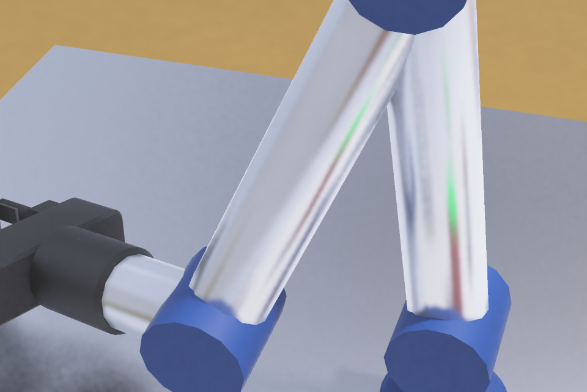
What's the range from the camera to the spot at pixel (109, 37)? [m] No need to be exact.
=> 2.96
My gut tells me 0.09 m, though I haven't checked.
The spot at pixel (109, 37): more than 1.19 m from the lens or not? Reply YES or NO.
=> YES
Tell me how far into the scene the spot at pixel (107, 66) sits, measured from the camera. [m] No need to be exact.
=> 1.11
